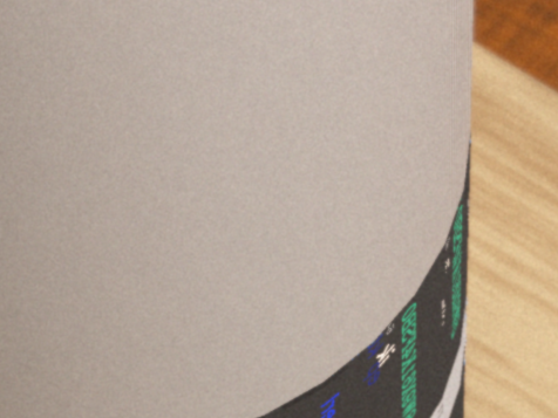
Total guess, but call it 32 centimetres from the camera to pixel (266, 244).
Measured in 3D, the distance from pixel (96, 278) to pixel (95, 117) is 3 centimetres.
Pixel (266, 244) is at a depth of 40 centimetres.
